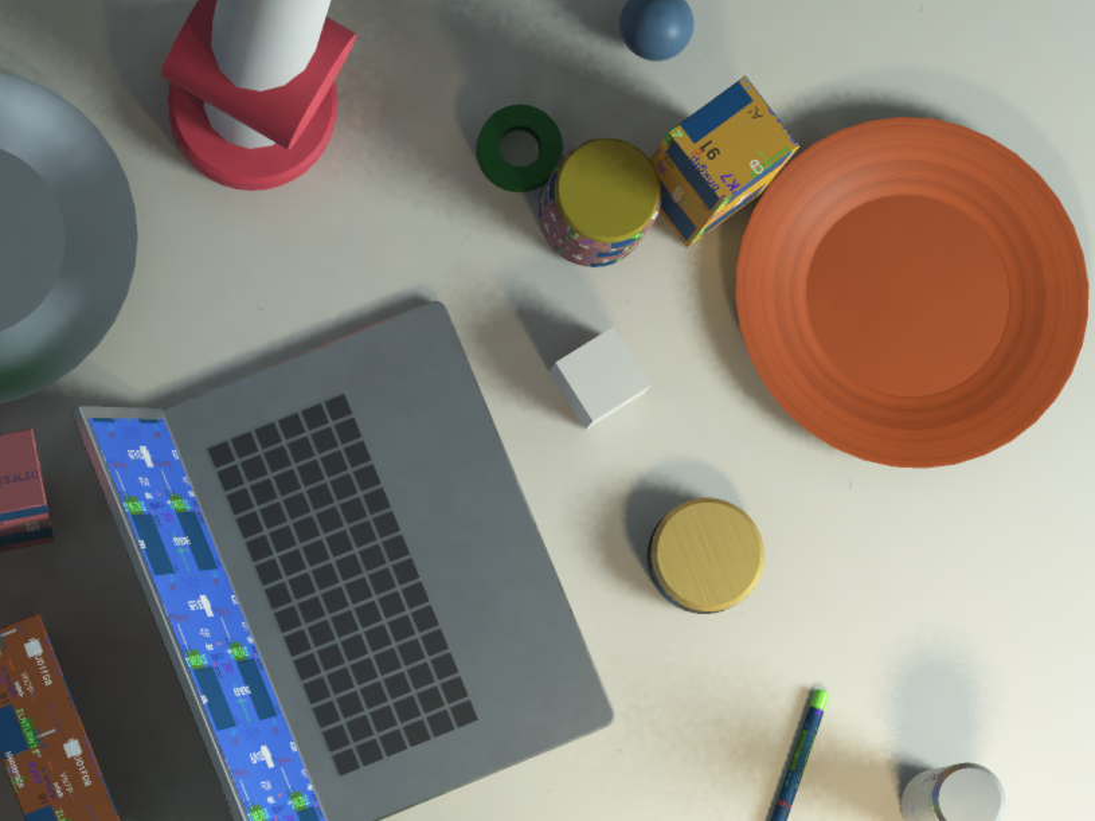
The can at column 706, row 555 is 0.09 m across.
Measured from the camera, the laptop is 3.29 m away.
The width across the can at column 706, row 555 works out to 0.09 m.
